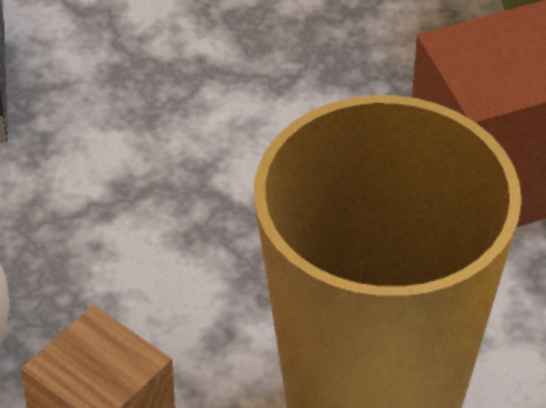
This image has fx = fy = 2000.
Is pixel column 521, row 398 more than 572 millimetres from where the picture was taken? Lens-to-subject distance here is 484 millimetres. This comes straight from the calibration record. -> No
